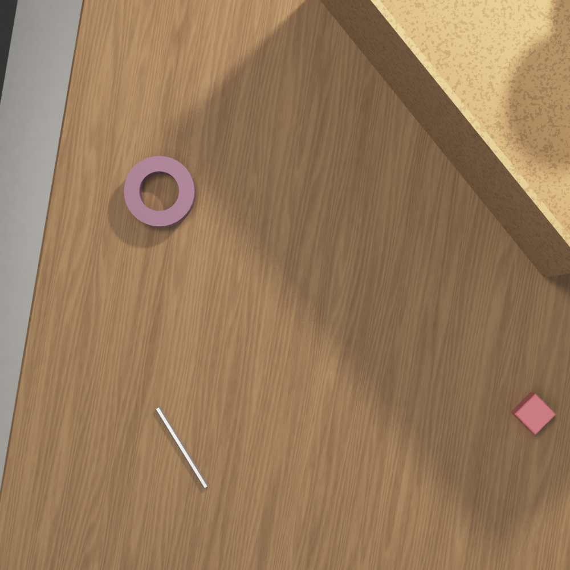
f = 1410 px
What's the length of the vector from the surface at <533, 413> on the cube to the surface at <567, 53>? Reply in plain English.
The straight-line distance between the surface at <533, 413> on the cube and the surface at <567, 53> is 11.6 in.

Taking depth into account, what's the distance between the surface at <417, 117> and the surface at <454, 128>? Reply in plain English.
From the surface at <417, 117> to the surface at <454, 128> it is 4 in.

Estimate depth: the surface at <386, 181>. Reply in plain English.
The camera sees the surface at <386, 181> at a depth of 45.3 in.

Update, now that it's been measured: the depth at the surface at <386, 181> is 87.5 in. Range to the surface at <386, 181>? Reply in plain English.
Seen from the camera, the surface at <386, 181> lies at a depth of 87.5 in.

